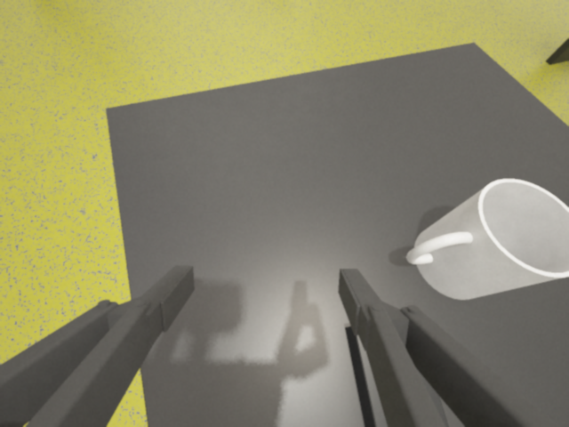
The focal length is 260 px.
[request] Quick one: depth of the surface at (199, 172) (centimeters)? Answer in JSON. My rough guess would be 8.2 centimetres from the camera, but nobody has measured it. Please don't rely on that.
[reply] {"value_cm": 34.3}
